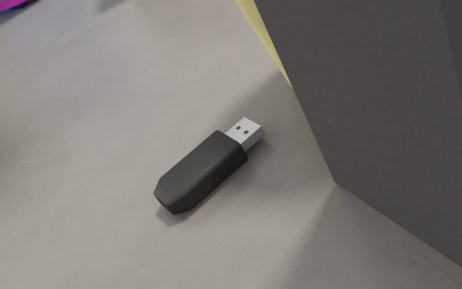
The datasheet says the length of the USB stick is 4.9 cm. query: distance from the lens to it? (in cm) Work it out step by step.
Actual span = 4.9 cm (your figure)
Endpoints: (162, 205), (256, 123)
Span in pixels = √((256 - 162)² + (205 - 123)²) = 125 px
Focal length ≈ 610 px
Depth = focal length · actual span / span in pixels = 610 · 4.9 / 125 = 23.9 cm
